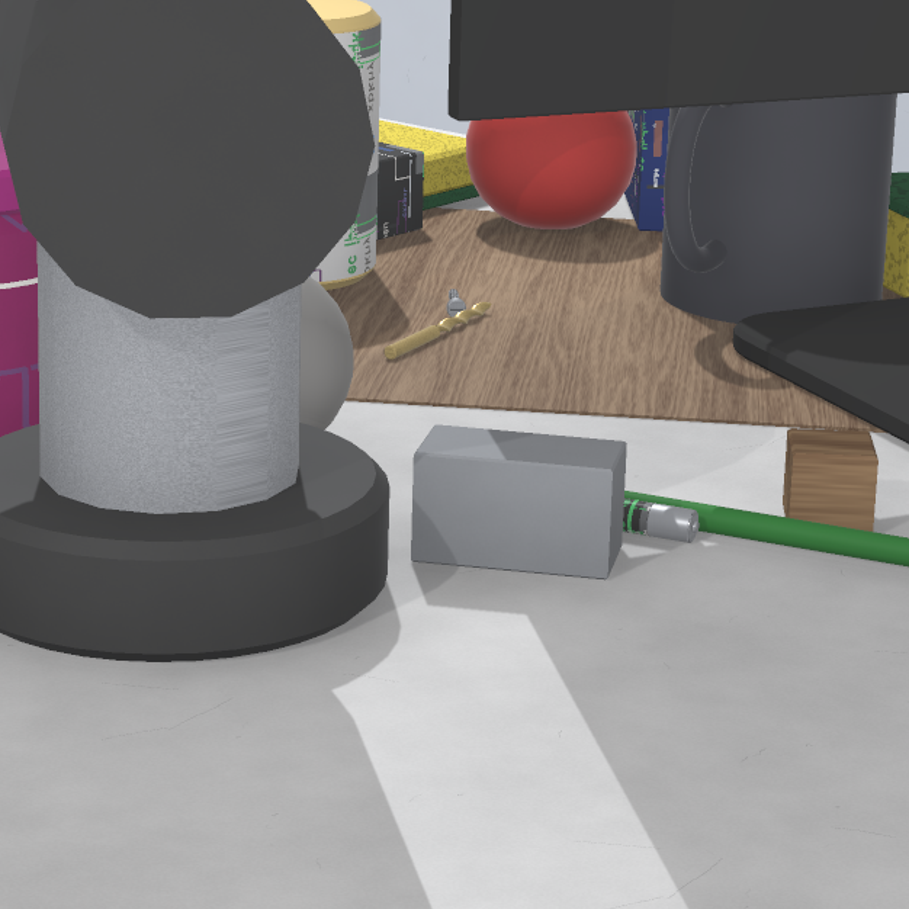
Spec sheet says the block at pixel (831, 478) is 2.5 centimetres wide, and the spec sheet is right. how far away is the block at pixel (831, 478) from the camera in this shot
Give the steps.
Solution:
Real span = 2.5 cm (from the question)
Edge pixels: (784, 475), (875, 481)
Span in pixels = sqrt((875 - 784)**2 + (481 - 475)**2) = 91 px
Focal length ~ 2820 px
Depth = focal length * real span / span in pixels = 2820 * 2.5 / 91 = 77.5 cm
